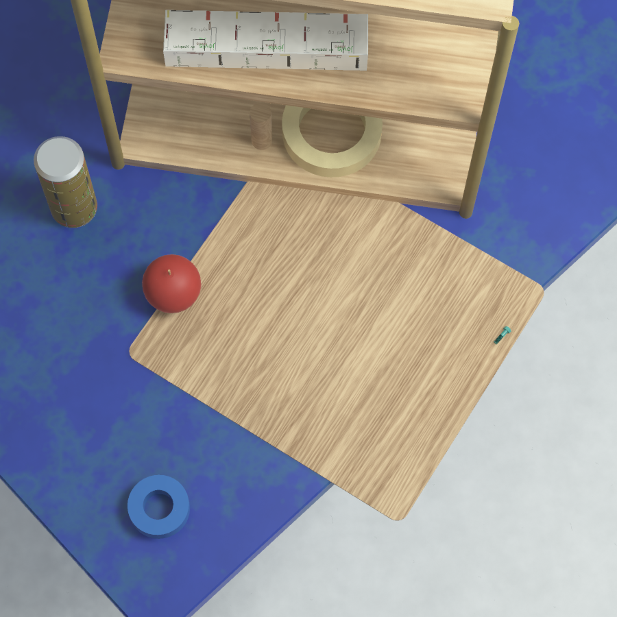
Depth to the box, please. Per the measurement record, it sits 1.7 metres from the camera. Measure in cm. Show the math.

Depth = 170.0 cm (from the question)
No estimate is needed, so the answer is 170.0 cm.
